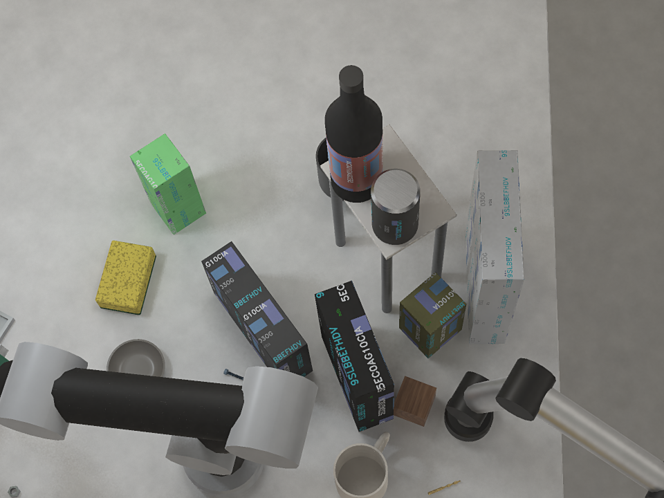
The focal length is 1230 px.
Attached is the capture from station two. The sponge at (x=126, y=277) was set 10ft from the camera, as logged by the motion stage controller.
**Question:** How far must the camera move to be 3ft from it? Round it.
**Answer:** That would be 7ft.

